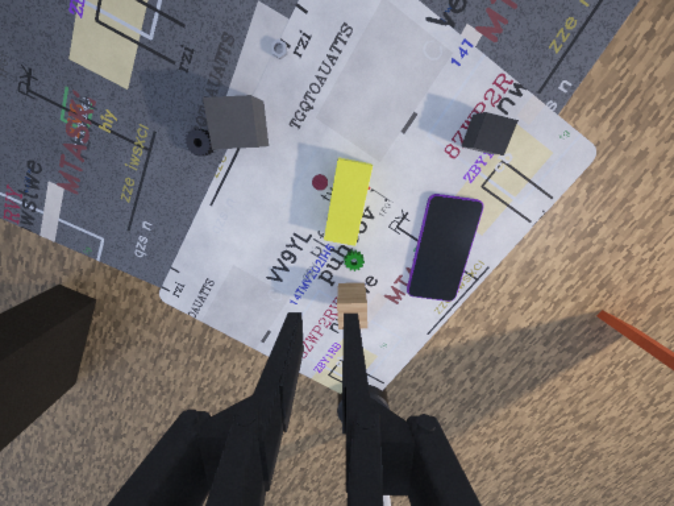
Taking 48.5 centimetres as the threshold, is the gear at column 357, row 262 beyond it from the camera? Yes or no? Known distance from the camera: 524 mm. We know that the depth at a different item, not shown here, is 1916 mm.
yes

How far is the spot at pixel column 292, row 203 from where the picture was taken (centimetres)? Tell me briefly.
Depth: 50.3 centimetres.

